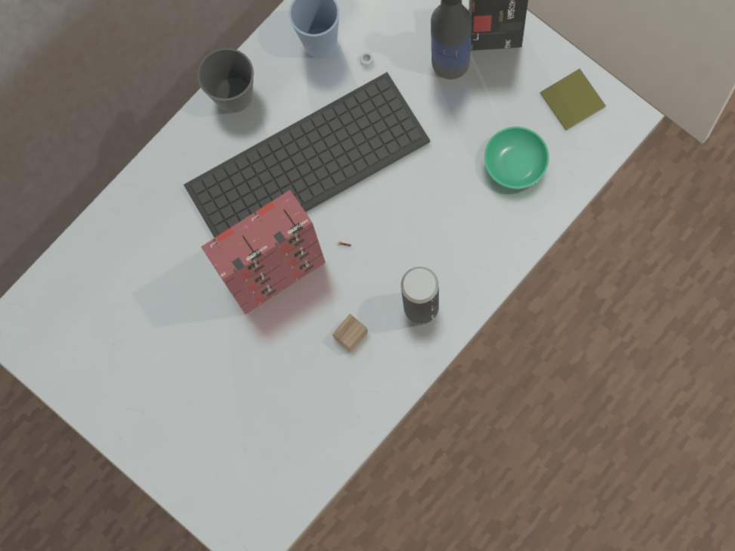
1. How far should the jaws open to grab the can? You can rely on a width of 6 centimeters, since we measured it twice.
For the can, the width is 6 centimeters.
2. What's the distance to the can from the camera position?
Measured from the camera, the can is 213 centimeters away.
